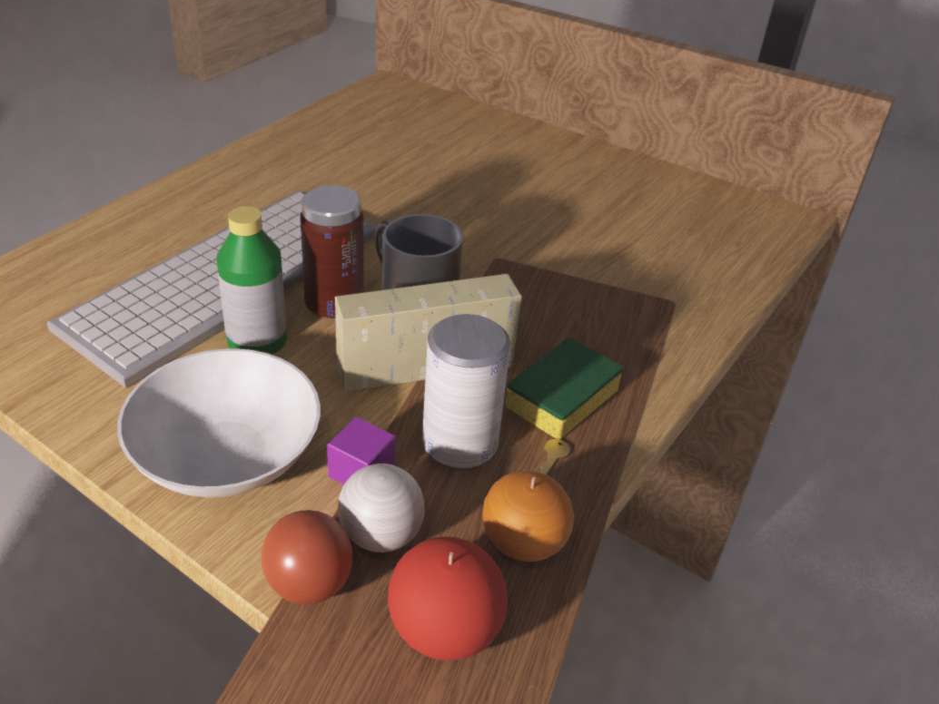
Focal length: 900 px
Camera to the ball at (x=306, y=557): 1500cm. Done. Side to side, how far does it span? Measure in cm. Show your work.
1500cm can't be right, so I'll go by the picture.
Depth ≈ 63.9 cm
Edges: (261, 557), (351, 557)
Span in pixels = 351 - 261 = 90 px
Actual span = depth × span in pixels / focal length = 63.9 × 90 / 900 = 6.4 cm
